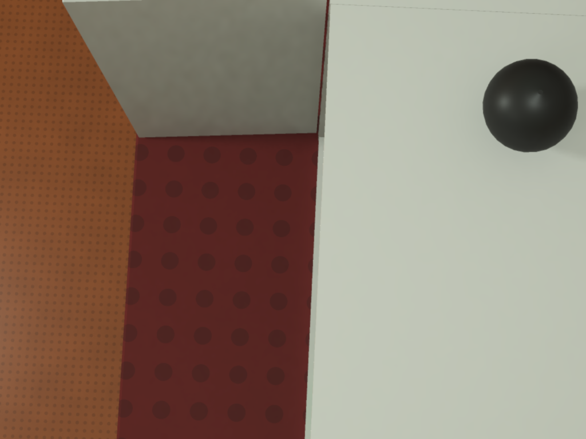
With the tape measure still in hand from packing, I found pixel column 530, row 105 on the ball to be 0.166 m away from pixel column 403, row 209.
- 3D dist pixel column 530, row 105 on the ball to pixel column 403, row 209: 0.166 m
